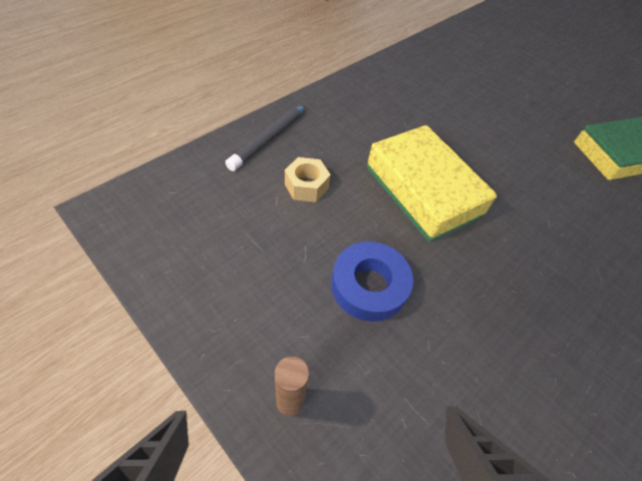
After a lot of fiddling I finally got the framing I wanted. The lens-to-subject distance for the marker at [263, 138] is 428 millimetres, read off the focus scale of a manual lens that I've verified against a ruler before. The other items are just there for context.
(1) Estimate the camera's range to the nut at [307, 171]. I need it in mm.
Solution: 410
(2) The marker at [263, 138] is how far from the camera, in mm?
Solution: 428
